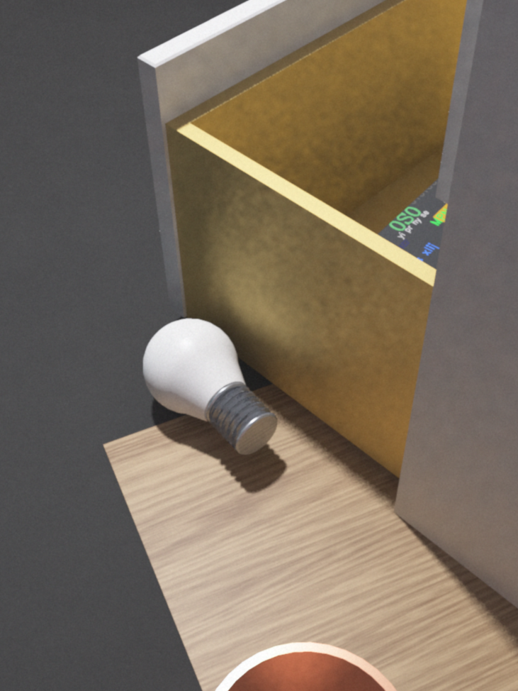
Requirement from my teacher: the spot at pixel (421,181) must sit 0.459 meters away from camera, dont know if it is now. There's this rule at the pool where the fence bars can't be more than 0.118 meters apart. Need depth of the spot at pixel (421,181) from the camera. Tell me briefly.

Approximately 0.582 meters.

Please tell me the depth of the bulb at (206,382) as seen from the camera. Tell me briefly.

0.436 meters from the camera.

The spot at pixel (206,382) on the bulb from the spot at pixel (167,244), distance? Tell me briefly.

Close to 0.082 meters.

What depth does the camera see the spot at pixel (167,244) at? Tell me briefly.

Around 0.472 meters.

